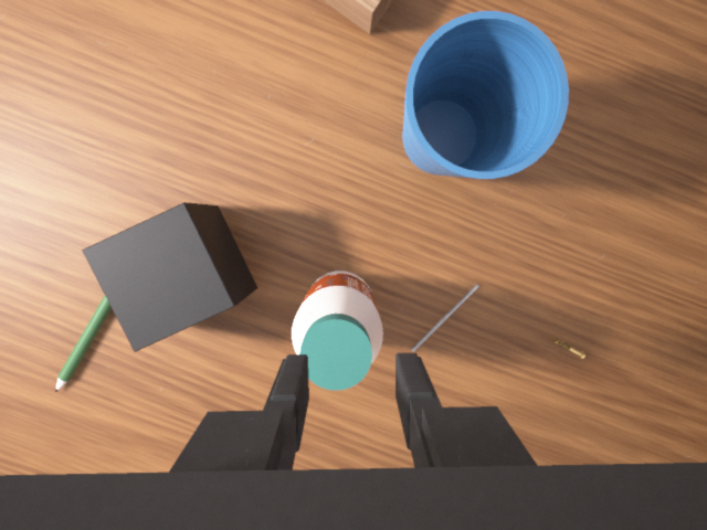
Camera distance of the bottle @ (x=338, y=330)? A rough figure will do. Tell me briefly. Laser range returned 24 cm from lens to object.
The stated value is 24 cm.

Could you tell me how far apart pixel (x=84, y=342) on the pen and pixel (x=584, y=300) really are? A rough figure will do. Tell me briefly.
I get 38 cm.

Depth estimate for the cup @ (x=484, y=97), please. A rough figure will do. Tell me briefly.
That's 33 cm.

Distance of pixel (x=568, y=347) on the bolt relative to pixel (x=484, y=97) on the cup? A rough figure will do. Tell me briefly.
20 cm

